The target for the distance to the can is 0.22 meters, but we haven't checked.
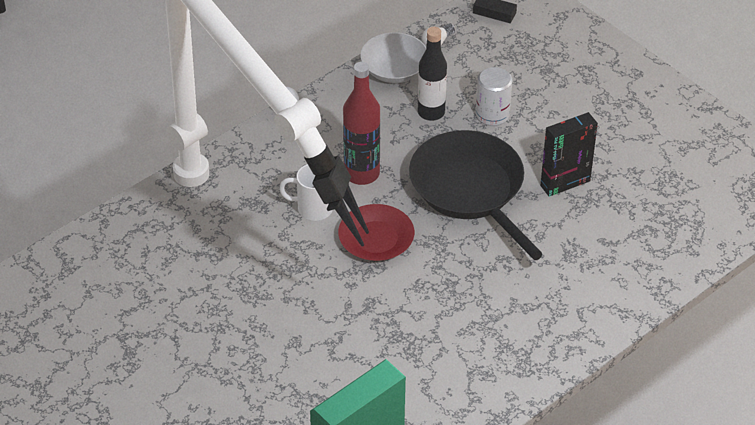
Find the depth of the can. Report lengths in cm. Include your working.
Actual size ≈ 12.4 cm
Endpoints: (491, 124), (495, 67)
Size in the image = √((495 - 491)² + (124 - 67)²) = 57 px
Focal length ≈ 1850 px
Depth = focal length × actual size / size in the image = 1850 × 12.4 / 57 = 402.5 cm
